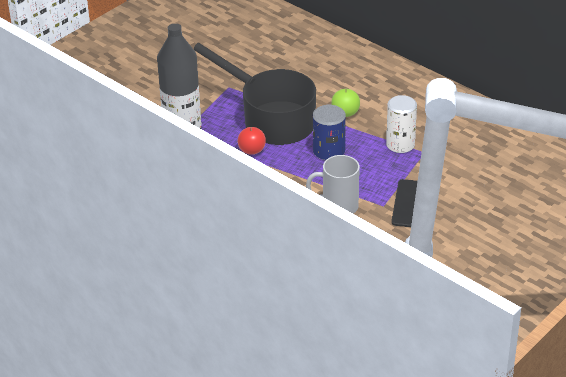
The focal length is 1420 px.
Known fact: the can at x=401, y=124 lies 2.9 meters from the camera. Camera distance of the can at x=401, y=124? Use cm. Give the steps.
Distance = 290.0 cm (as stated)
No estimate is needed, so the answer is 290.0 cm.
